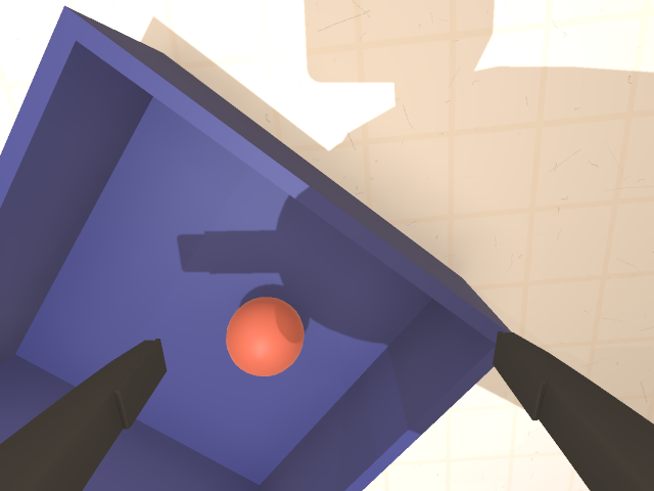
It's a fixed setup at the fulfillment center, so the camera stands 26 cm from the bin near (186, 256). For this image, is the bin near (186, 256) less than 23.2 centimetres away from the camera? Nope.
